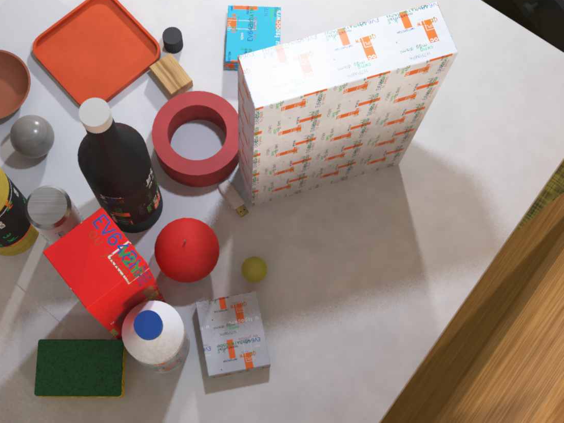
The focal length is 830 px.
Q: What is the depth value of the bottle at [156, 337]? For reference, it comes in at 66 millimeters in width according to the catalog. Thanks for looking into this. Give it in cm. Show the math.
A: True size = 6.6 cm (as stated)
Opposite edges: (135, 358), (178, 315)
Apparent size = sqrt((178 - 135)^2 + (358 - 315)^2) = 61 px
Distance = focal length * true size / apparent size = 830 * 6.6 / 61 = 89.8 cm
